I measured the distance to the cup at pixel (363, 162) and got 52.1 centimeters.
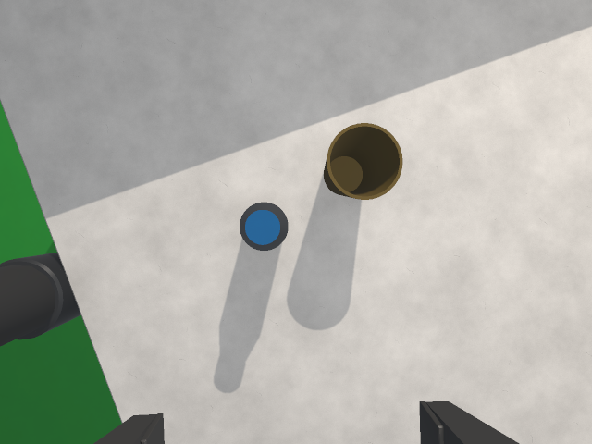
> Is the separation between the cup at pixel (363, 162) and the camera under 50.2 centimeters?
no
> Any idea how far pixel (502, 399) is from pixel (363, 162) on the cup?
37.2 centimeters
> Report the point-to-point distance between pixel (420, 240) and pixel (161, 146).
36.1 centimeters
